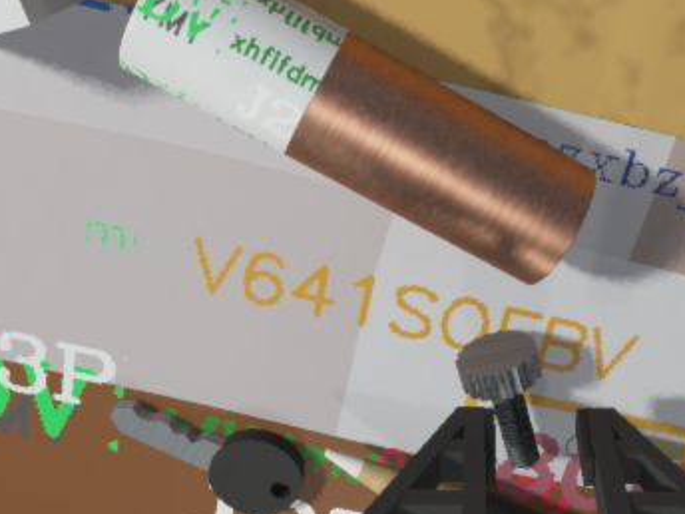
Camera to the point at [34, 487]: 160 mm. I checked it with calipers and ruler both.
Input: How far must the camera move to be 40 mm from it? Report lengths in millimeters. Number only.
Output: 120
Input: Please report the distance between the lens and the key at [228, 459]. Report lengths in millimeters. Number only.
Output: 148
